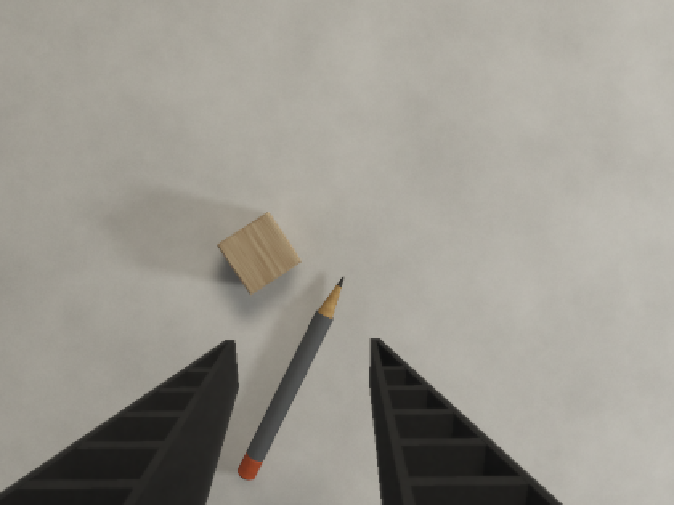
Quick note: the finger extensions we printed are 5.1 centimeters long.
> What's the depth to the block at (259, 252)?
19.9 centimeters.
